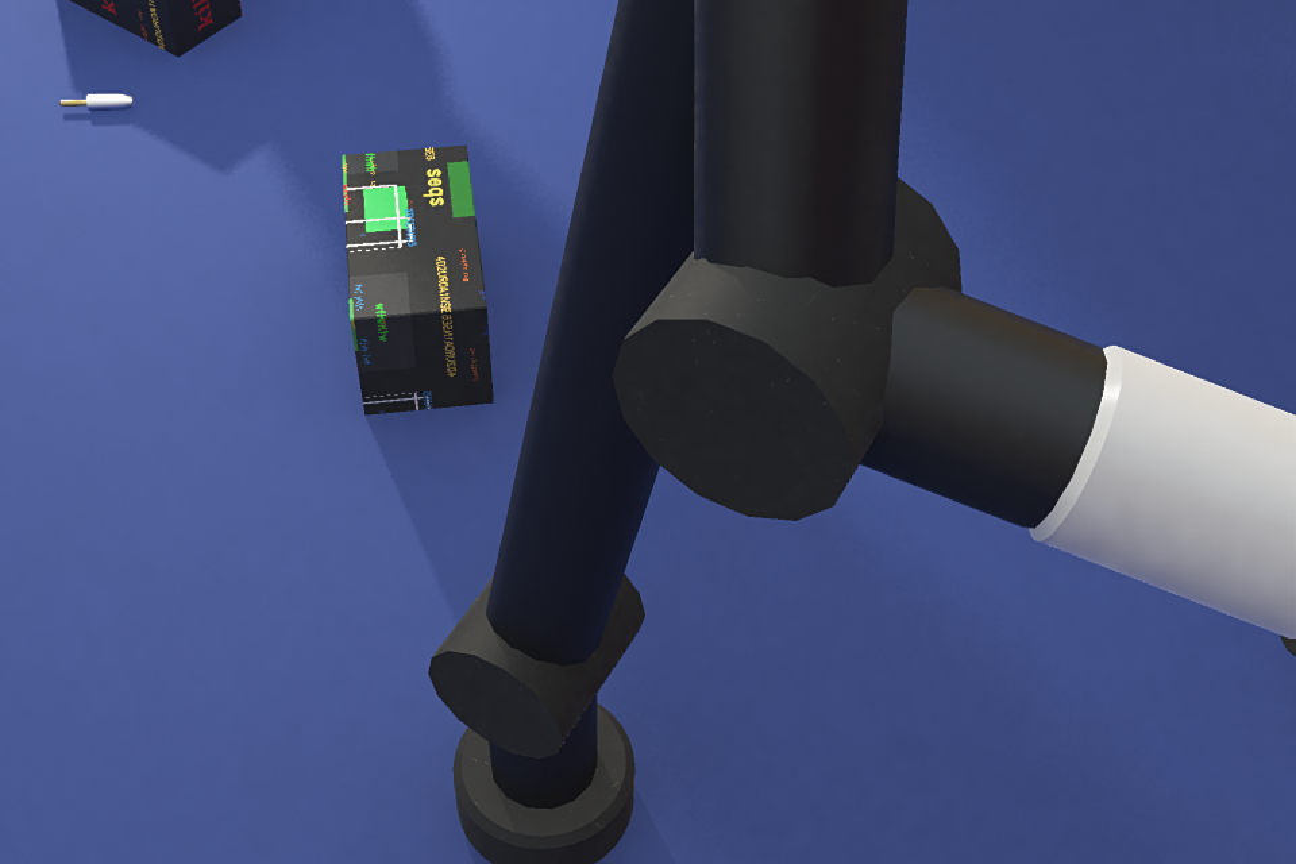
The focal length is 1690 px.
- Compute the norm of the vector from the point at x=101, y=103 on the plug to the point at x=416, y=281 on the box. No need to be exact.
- Roughly 0.33 m
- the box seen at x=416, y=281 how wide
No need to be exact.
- Roughly 0.07 m
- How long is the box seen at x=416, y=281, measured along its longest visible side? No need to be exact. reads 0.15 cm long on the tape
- 0.15 cm can't be right. It looks like about 0.15 m.
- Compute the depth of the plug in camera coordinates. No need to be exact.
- Roughly 1.08 m
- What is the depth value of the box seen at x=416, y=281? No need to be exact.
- Roughly 0.89 m
